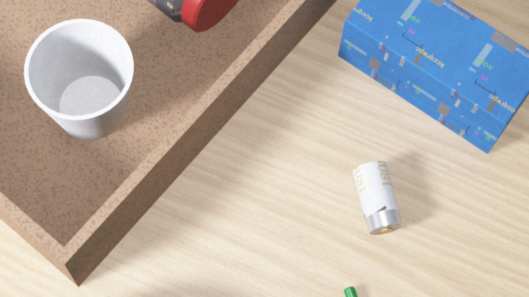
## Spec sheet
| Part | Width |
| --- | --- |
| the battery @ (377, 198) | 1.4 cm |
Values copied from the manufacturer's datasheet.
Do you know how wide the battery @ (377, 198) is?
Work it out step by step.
Actual span ≈ 1.4 cm (as stated)
Answer: 1.4 cm
